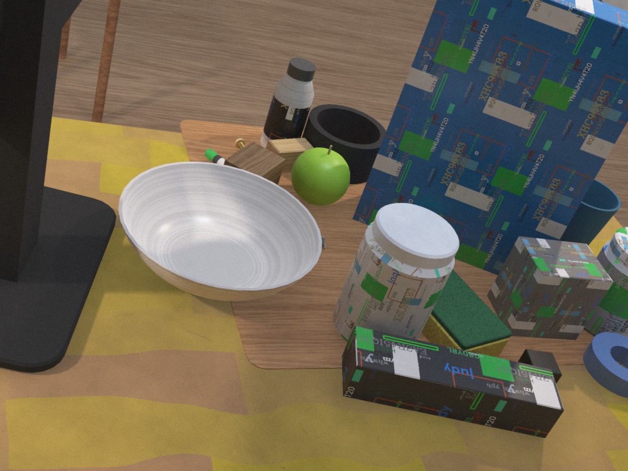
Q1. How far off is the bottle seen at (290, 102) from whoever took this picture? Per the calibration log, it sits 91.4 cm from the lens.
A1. Relative to the camera, the bottle seen at (290, 102) sits at a depth of 91.4 cm.

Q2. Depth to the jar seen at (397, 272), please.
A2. The z-distance from the camera to the jar seen at (397, 272) is 66.8 cm.

